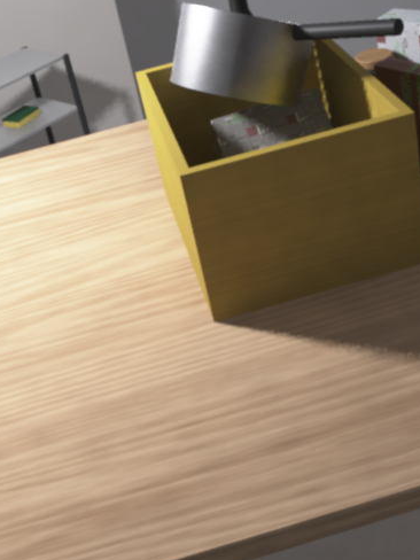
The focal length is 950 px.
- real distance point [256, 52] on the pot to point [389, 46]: 40 centimetres
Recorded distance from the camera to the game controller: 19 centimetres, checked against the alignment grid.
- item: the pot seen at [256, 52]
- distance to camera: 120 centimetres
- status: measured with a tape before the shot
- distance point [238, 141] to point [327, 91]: 17 centimetres
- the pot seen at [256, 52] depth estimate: 120 centimetres
